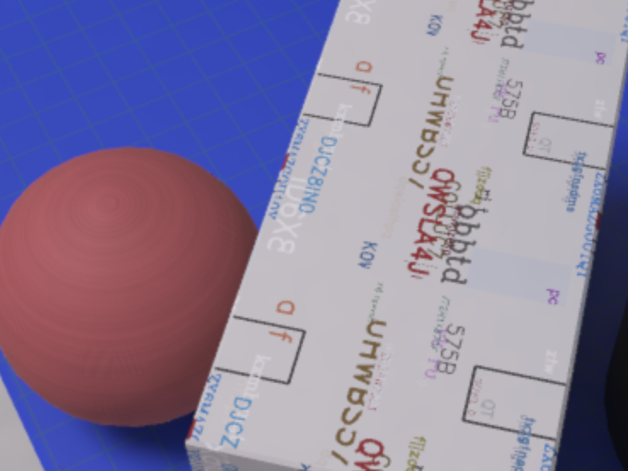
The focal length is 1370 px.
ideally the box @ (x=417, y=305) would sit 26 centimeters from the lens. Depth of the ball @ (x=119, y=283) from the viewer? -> I'd estimate 29.6 centimeters.
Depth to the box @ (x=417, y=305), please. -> Estimated at 26.5 centimeters.
